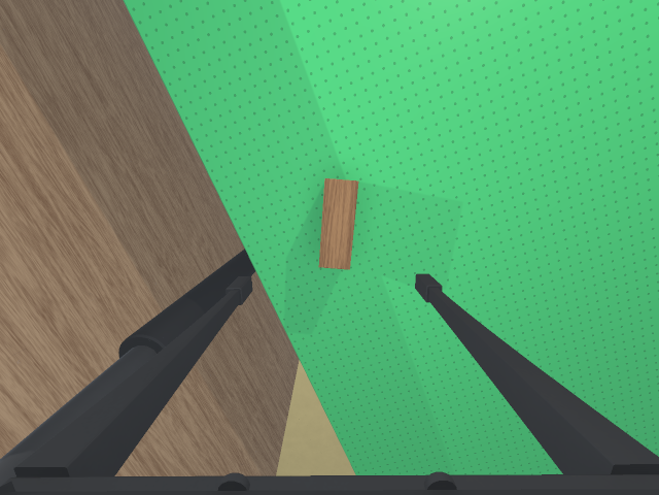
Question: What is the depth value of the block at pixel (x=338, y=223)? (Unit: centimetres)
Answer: 33.3 cm from the camera.

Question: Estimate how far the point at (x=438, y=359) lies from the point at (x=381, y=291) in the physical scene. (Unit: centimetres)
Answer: Just about 16.4 cm.

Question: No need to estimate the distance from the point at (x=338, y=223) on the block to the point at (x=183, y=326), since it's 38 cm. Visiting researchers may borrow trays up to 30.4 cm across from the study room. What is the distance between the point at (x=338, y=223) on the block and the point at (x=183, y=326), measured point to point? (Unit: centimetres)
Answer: 38 cm, as you mentioned.

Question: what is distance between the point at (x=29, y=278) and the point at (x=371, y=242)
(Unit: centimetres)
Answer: Straight line: 57.2 cm.

